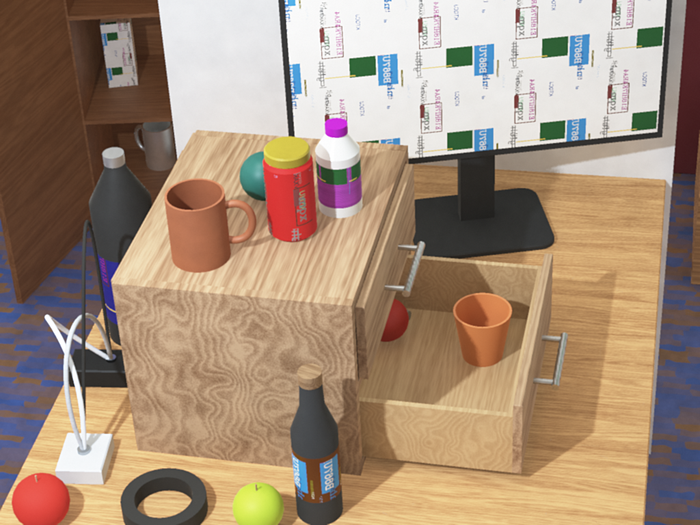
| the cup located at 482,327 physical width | 0.07 m |
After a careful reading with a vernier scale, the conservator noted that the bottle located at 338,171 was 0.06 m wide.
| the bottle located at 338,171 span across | 0.06 m |
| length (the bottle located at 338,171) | 0.14 m |
